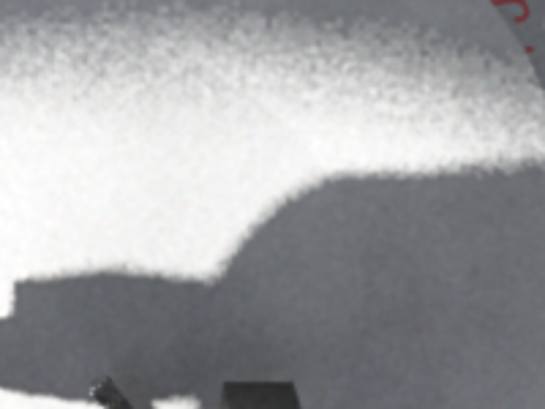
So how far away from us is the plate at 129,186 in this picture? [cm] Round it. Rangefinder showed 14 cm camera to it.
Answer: 14 cm.
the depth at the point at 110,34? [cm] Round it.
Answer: That's 13 cm.
